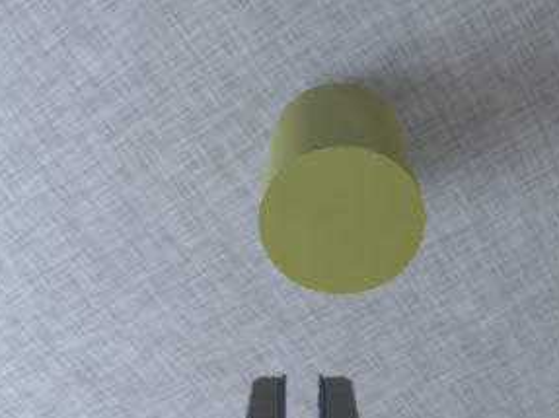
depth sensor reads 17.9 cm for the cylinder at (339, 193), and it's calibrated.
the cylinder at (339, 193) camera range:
17.9 cm
